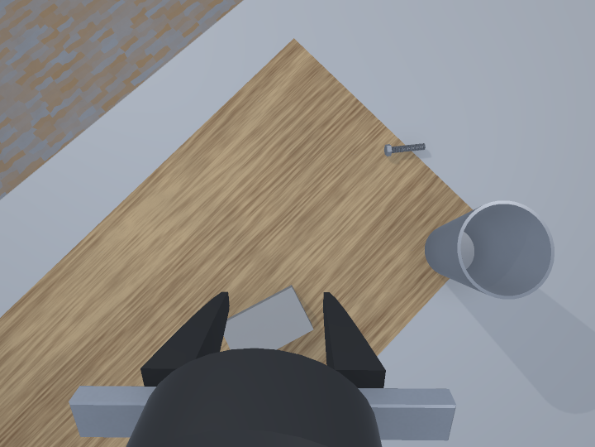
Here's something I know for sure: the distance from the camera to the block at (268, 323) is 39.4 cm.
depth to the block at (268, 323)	39.4 cm
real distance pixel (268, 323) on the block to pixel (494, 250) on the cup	25.8 cm
